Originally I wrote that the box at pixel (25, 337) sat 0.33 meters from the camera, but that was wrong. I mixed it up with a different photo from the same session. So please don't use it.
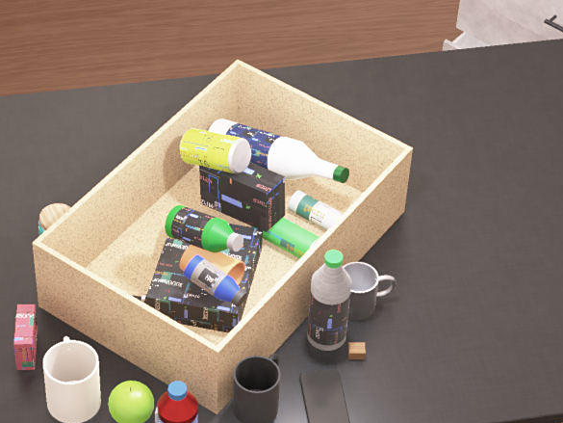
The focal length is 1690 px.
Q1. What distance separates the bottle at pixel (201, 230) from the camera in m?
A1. ~2.93 meters

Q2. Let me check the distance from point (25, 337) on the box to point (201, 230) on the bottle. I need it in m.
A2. ~0.35 meters

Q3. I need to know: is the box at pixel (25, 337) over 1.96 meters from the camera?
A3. yes

